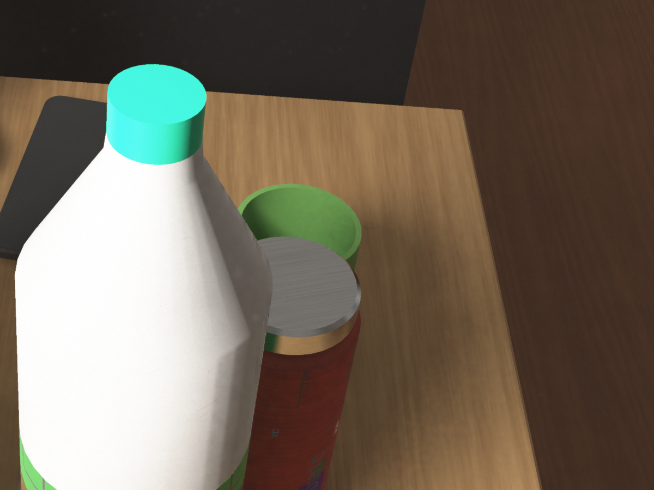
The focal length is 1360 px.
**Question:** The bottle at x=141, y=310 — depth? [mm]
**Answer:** 433 mm.

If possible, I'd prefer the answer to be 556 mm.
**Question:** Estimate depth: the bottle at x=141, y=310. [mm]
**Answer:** 433 mm.

